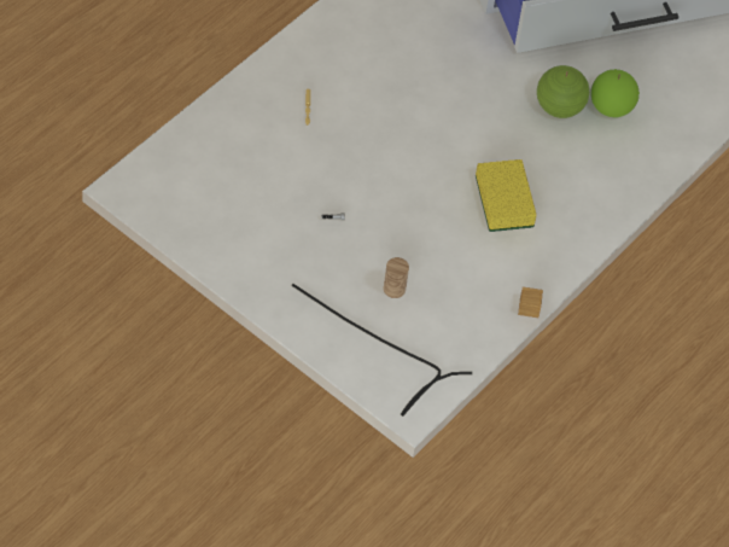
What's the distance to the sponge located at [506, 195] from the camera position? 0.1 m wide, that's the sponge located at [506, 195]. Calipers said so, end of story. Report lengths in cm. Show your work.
True size = 10.0 cm (from the question)
Edges: (481, 201), (529, 189)
Size in the image = sqrt((529 - 481)^2 + (201 - 189)^2) = 49 px
Focal length ≈ 2400 px
Depth = focal length * true size / size in the image = 2400 * 10.0 / 49 = 489.8 cm
